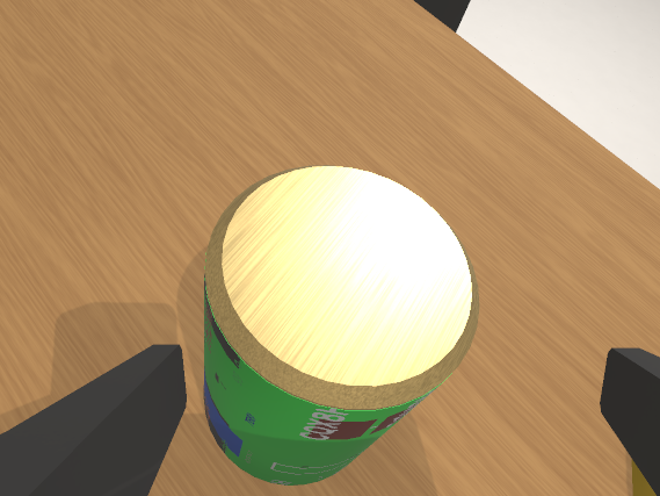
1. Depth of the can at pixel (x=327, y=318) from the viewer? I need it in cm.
12.1
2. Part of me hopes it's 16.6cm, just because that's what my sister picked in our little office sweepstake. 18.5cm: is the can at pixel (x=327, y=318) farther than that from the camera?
nope
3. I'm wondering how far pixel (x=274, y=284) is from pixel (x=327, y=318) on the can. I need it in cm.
1.5
